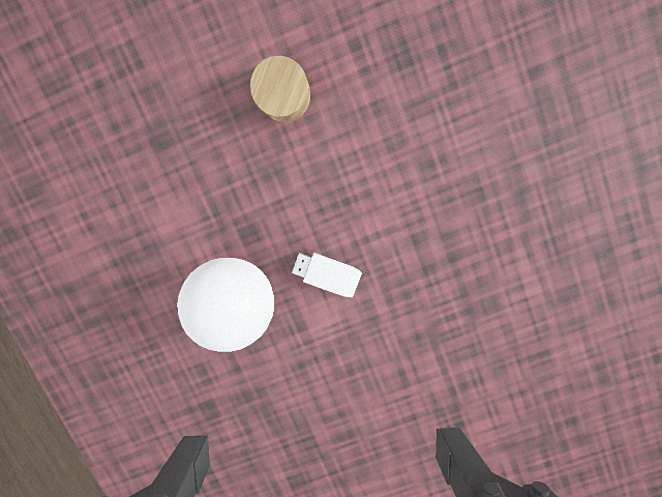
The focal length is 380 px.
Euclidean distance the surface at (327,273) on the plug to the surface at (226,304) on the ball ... 2.8 in
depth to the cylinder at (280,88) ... 8.5 in
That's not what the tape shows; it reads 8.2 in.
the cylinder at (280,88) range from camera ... 8.2 in
